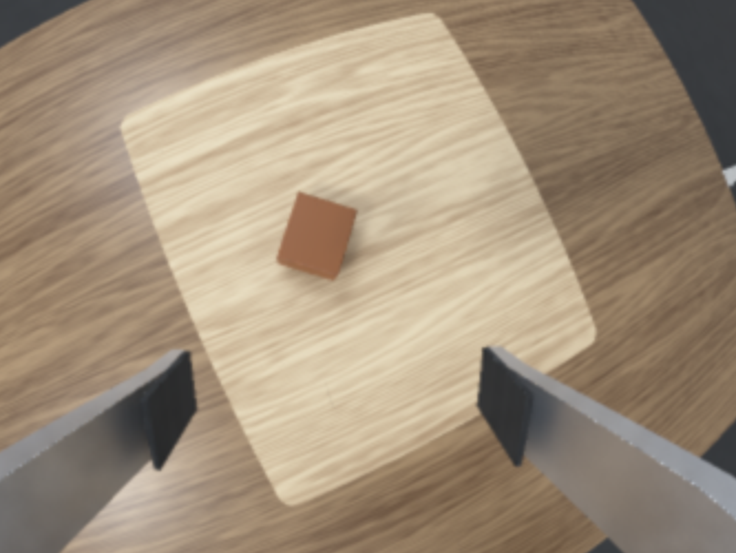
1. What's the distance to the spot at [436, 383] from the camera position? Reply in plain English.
Somewhere near 11.9 in.
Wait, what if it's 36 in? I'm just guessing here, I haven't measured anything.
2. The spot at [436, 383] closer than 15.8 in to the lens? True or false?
True
